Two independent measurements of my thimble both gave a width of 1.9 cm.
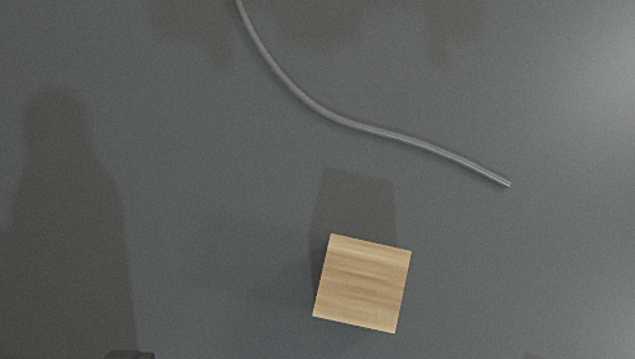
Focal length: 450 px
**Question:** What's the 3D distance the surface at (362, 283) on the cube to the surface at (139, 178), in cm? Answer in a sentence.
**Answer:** The distance from the surface at (362, 283) on the cube to the surface at (139, 178) is 13.2 cm.

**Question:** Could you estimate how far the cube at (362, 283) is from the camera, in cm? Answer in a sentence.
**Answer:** The cube at (362, 283) has a depth from the camera of 19.6 cm.

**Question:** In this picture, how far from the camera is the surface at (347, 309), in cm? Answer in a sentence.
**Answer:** Relative to the camera, the surface at (347, 309) sits at a depth of 19.3 cm.

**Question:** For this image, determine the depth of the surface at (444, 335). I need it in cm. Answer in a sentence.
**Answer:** The distance from the camera to the surface at (444, 335) is 22.5 cm.

